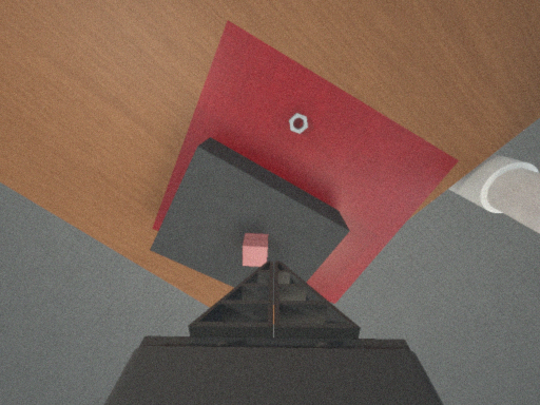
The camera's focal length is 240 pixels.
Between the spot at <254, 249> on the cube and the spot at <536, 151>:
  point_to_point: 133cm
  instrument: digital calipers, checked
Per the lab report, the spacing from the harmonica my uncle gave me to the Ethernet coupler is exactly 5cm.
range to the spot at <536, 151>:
98cm.
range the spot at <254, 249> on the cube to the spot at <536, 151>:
133cm.
